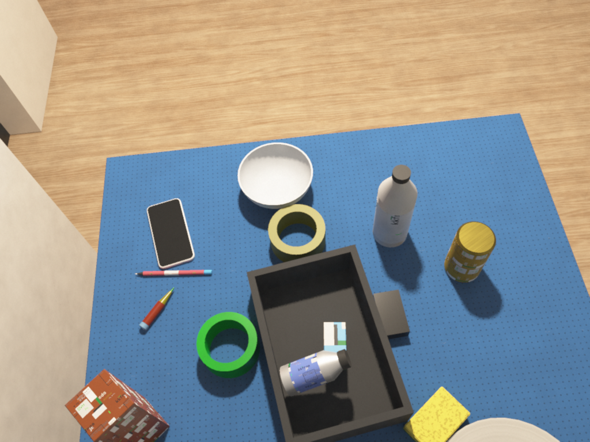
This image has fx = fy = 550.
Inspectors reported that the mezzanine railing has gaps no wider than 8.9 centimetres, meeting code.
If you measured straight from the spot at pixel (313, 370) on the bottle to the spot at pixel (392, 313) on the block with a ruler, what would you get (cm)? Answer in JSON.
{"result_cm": 19.6}
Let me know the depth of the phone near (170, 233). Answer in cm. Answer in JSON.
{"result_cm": 109.7}
